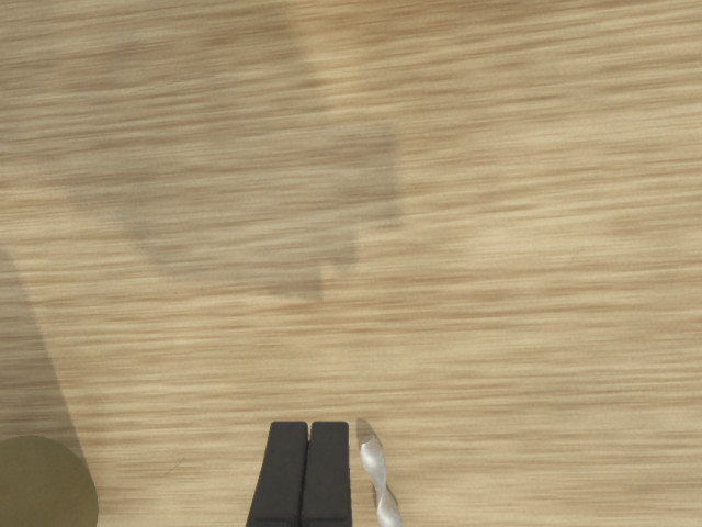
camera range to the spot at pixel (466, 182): 15.3 centimetres
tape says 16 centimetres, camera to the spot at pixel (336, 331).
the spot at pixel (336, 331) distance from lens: 16 centimetres
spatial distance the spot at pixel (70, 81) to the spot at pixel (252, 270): 9.1 centimetres
